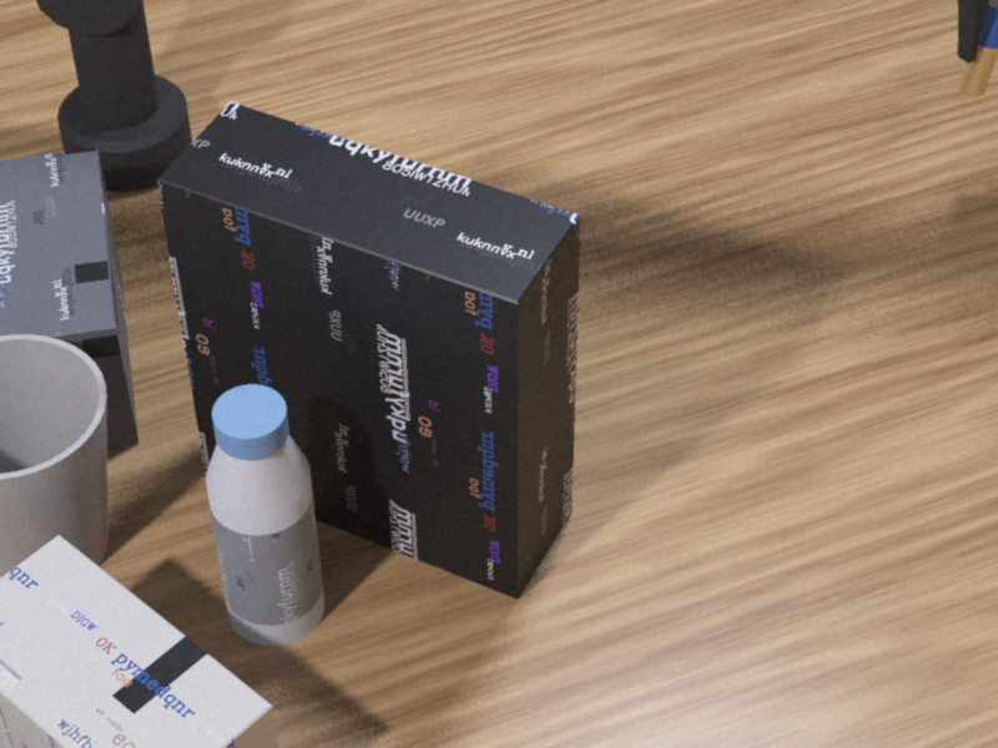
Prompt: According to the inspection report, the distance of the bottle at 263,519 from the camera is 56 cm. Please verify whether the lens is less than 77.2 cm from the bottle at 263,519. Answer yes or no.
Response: Yes.

